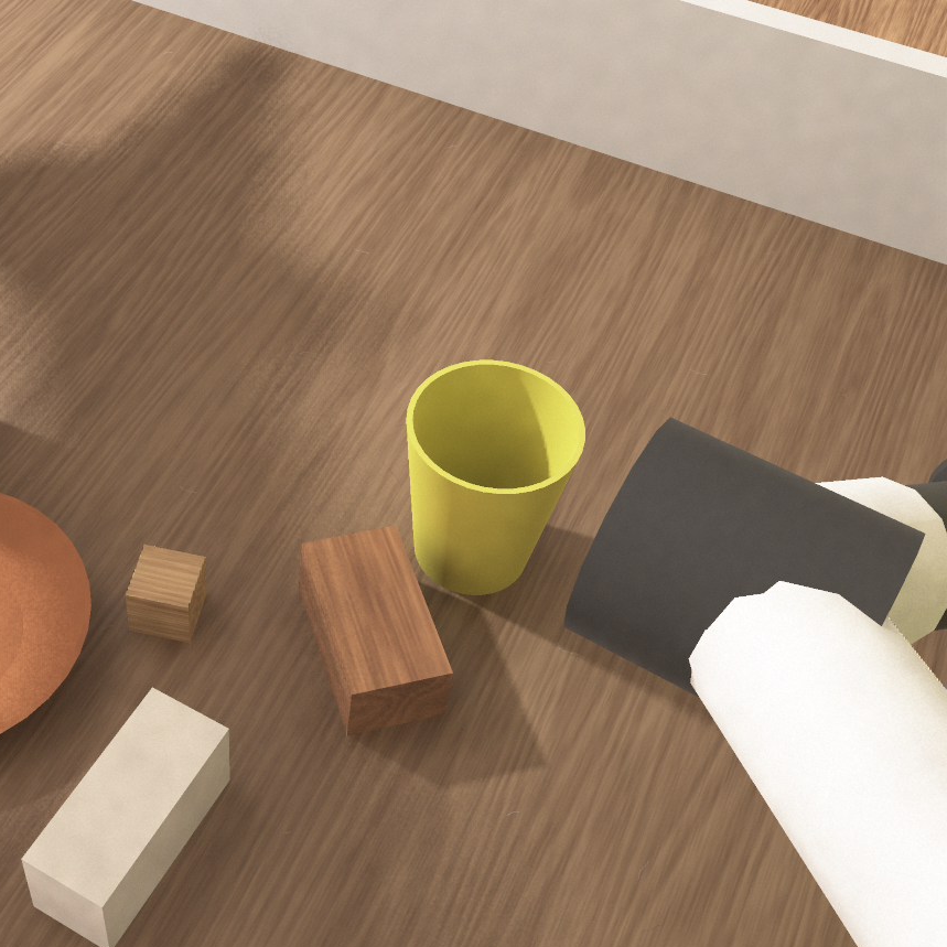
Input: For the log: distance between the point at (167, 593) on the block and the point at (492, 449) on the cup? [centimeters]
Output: 18.6 centimetres
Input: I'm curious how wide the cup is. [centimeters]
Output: 7.5 centimetres
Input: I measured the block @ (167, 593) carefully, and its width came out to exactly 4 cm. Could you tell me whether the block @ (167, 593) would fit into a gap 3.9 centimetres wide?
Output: No
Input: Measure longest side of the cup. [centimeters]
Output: 12.6 centimetres
